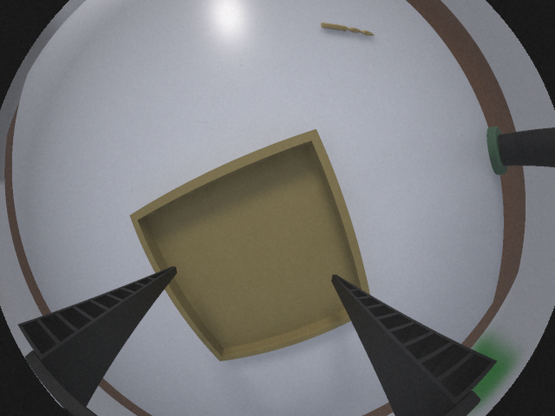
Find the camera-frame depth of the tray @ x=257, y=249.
About 0.134 m.
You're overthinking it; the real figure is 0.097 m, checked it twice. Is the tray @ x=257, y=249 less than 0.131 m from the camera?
Yep.
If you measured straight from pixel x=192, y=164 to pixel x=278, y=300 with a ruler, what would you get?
About 0.094 m.
